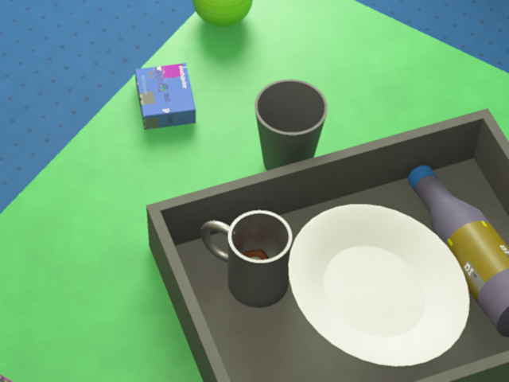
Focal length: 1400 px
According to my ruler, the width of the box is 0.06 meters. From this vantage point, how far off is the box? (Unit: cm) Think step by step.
Actual size = 6.0 cm (from the question)
Opposite edges: (138, 99), (192, 92)
Size in pixels = √((192 − 138)² + (99 − 92)²) = 54 px
Distance = focal length × actual size ÷ size in pixels = 1400 × 6.0 ÷ 54 = 155.6 cm
